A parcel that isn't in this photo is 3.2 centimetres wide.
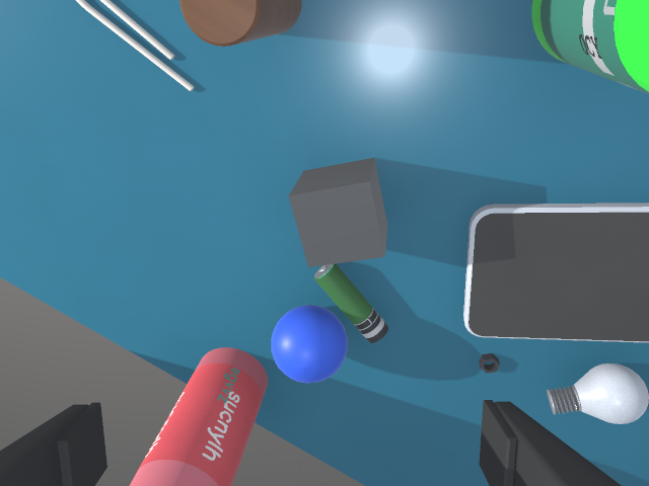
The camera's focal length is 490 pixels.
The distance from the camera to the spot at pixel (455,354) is 28.4 centimetres.
